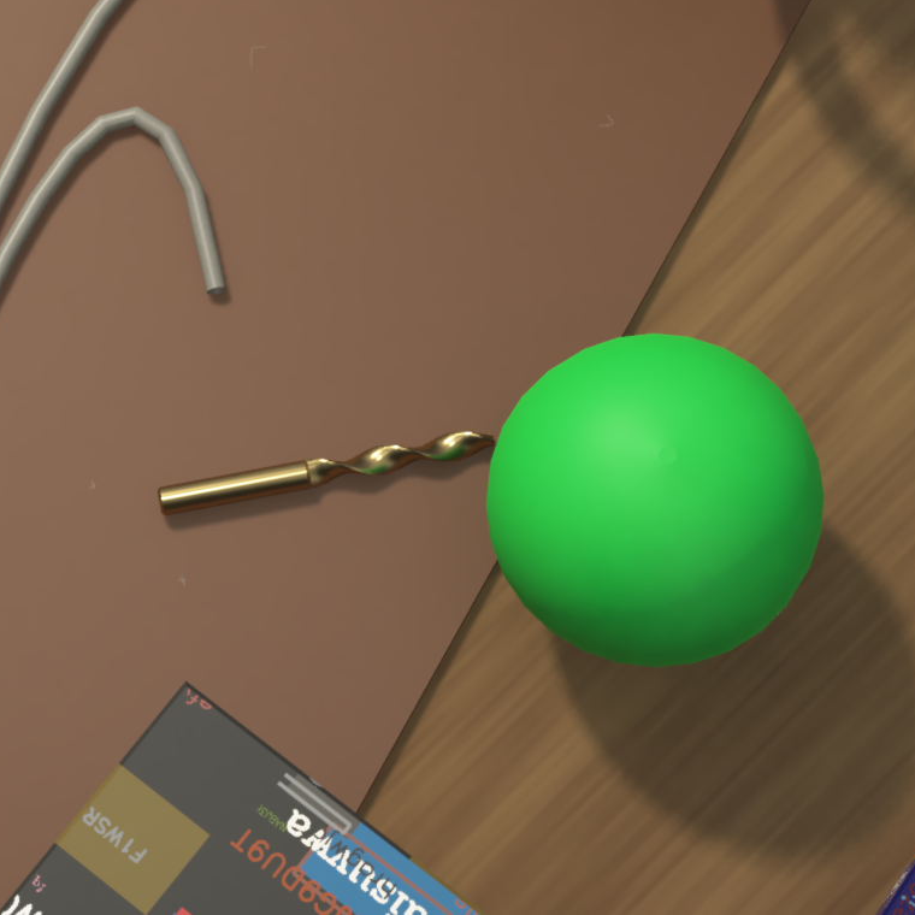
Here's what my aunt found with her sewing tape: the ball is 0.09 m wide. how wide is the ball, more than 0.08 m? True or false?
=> true
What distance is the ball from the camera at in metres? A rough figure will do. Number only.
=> 0.92
